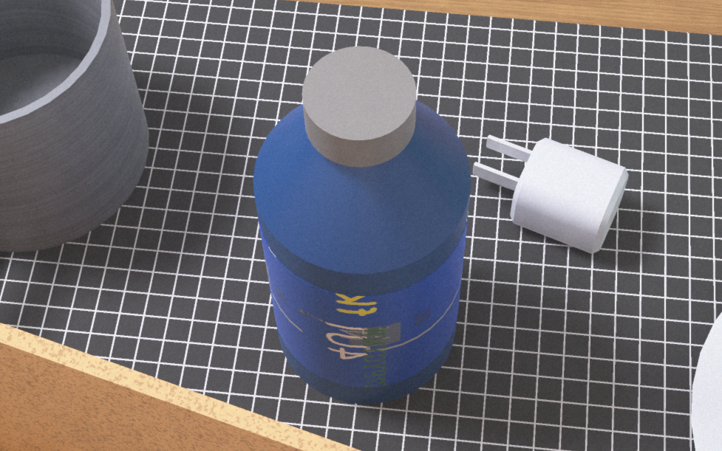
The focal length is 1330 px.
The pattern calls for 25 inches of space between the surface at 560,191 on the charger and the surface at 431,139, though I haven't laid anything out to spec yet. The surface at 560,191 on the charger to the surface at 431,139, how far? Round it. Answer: Around 4 inches, point to point.
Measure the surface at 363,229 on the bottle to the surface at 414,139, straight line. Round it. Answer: That's roughly 1 inch.
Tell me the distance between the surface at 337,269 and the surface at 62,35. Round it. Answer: Somewhere around 8 inches.
